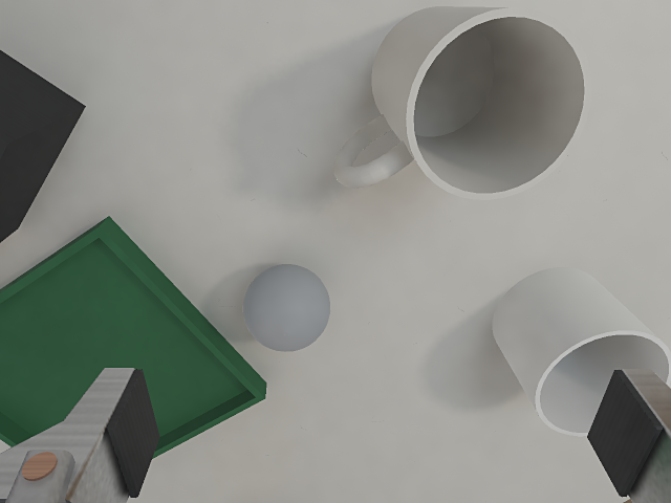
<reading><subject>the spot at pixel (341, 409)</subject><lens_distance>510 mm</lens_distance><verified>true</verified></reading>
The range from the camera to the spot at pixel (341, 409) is 510 mm.
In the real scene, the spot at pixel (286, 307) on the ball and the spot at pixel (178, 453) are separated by 272 mm, point to point.
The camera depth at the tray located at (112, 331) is 442 mm.
